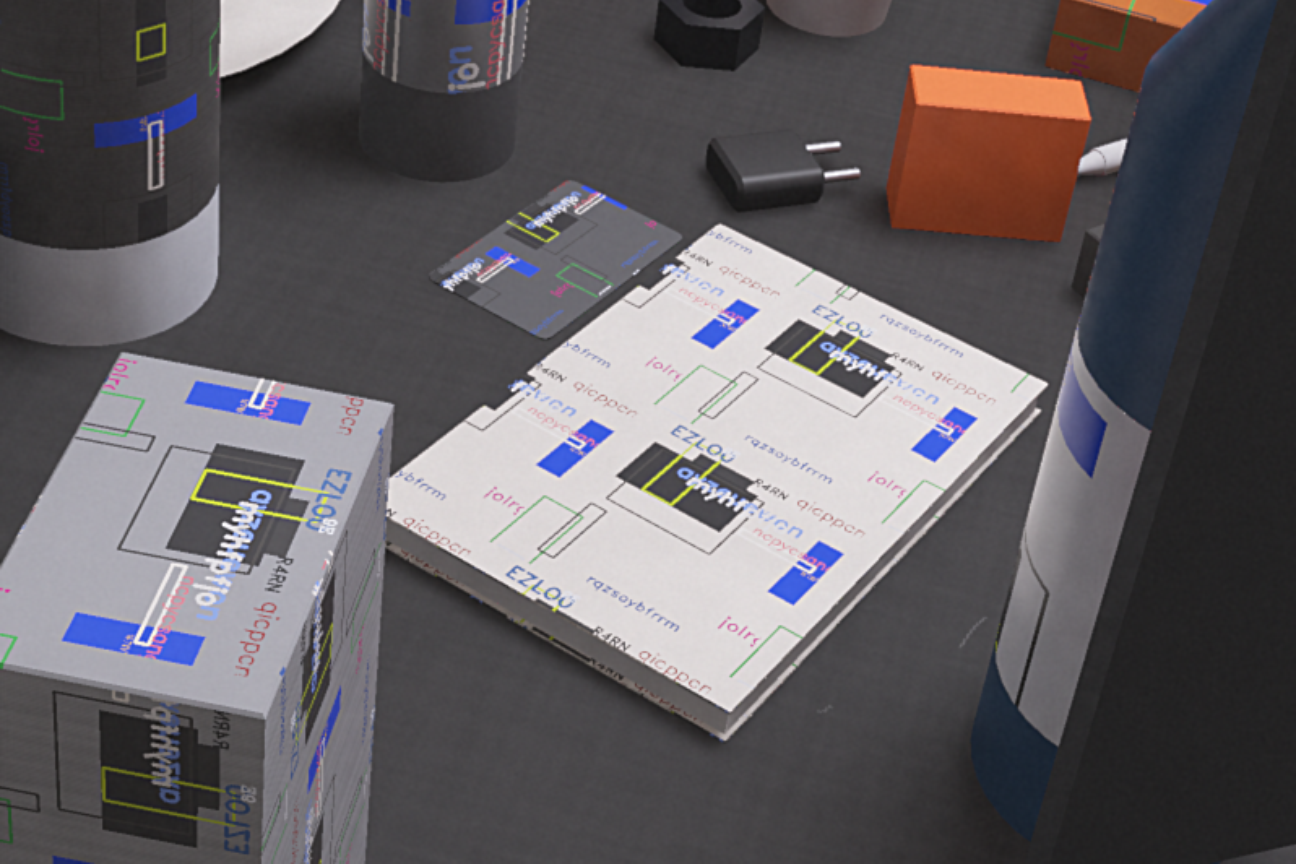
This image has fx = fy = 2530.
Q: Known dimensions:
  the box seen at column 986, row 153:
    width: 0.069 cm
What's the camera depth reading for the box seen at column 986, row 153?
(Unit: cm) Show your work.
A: 0.069 cm can't be right, so I'll go by the picture.
Real size ≈ 6.9 cm
Edges: (895, 145), (1078, 163)
Size in the image = √((1078 - 895)² + (163 - 145)²) = 184 px
Distance from the camera = focal length × real size / size in the image = 2530 × 6.9 / 184 = 94.9 cm
